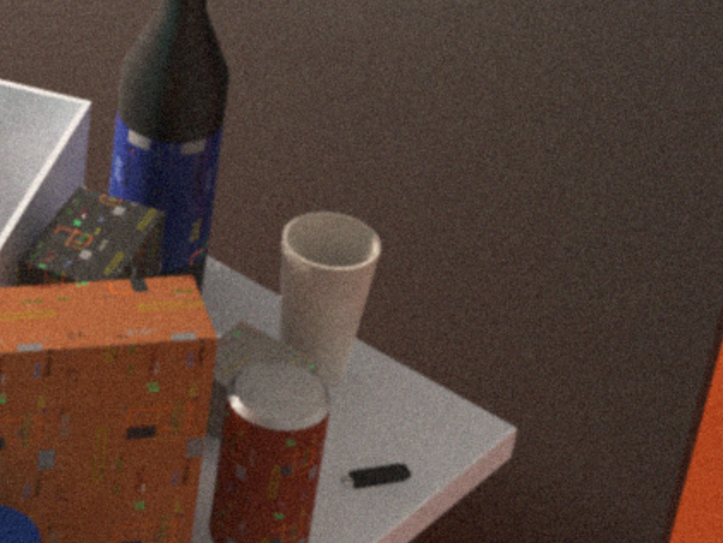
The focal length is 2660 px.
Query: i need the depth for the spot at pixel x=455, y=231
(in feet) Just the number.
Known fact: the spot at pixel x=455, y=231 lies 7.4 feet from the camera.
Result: 7.4
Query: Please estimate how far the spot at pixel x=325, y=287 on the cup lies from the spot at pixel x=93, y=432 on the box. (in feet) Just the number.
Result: 1
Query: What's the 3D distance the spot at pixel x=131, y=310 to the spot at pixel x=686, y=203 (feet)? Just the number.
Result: 2.1
